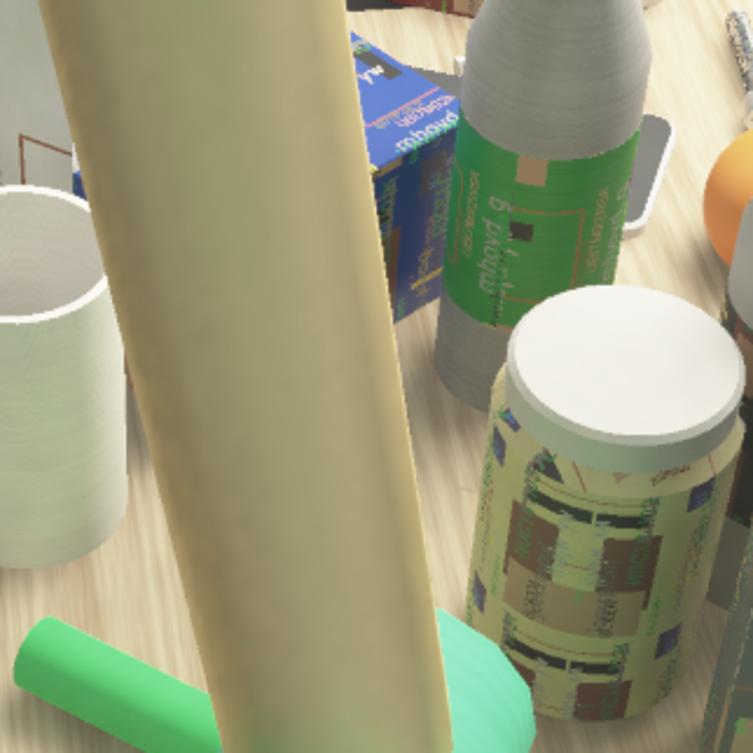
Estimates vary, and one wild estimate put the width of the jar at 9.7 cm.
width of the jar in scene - 7.1 cm.
